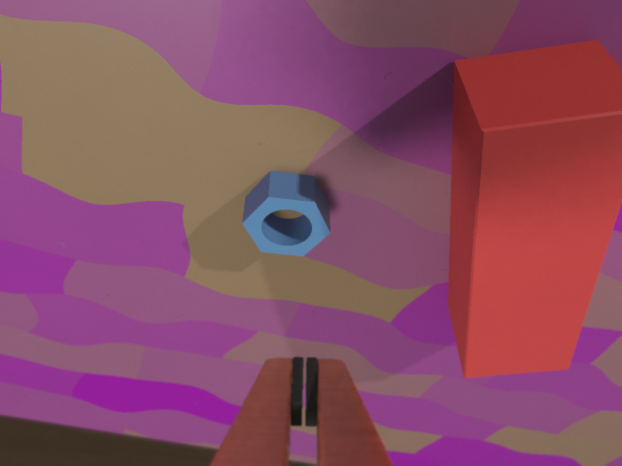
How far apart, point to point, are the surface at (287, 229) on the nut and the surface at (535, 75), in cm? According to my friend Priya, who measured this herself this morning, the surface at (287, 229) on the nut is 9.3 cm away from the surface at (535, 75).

I get 9.3 cm.

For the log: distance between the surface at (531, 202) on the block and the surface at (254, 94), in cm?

Straight line: 8.4 cm.

